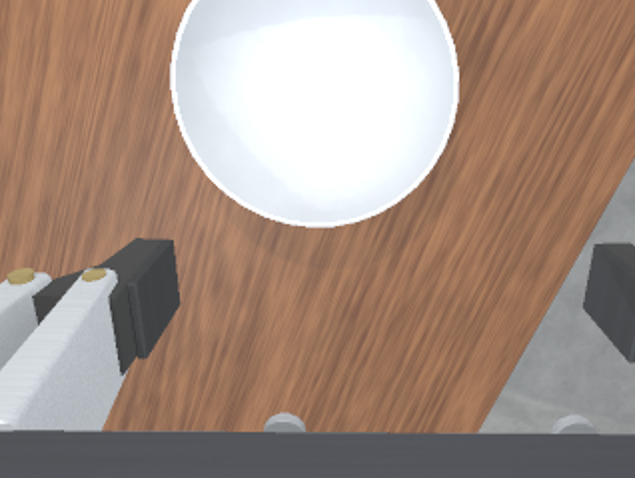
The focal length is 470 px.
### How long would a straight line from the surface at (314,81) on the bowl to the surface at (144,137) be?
~138 millimeters

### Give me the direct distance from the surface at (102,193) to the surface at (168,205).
~52 millimeters

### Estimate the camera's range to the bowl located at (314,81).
~330 millimeters

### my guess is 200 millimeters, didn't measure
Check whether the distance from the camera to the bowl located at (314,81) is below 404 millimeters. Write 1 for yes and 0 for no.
1

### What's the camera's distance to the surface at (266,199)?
~330 millimeters

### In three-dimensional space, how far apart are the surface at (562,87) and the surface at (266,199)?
~228 millimeters

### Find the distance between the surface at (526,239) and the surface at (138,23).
~335 millimeters

